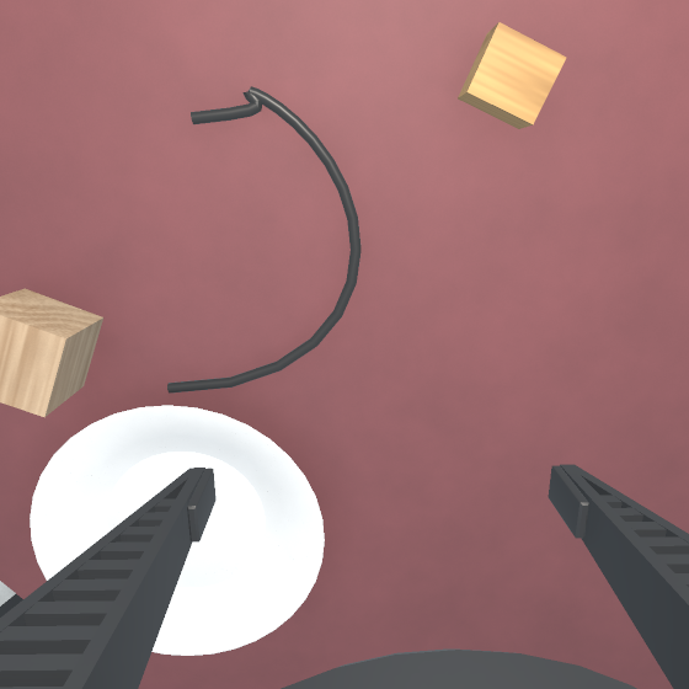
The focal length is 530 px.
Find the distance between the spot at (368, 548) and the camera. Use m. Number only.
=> 0.391
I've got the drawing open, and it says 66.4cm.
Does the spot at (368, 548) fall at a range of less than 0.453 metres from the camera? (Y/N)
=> N.
